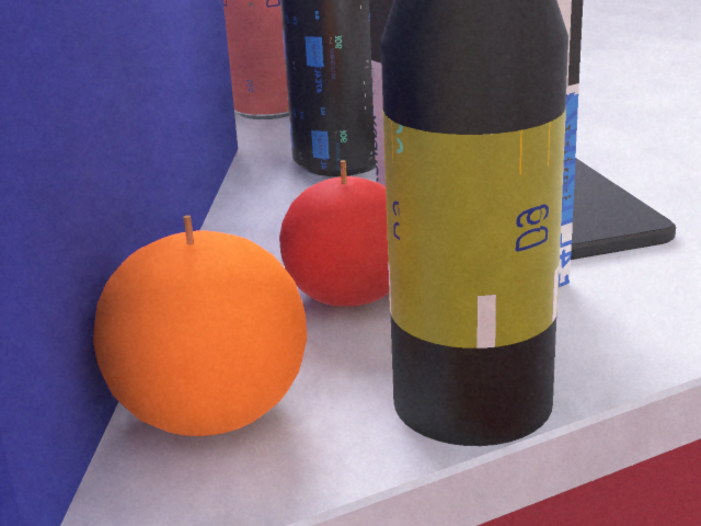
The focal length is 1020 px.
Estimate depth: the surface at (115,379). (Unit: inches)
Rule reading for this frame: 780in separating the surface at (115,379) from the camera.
I think there's been a mix-up: it looks like 13.7in, not 780in.
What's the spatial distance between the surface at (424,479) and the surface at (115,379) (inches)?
About 4.4in.
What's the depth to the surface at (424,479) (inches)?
About 13.6in.
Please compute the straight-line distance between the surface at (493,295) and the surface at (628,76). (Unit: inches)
About 19.8in.
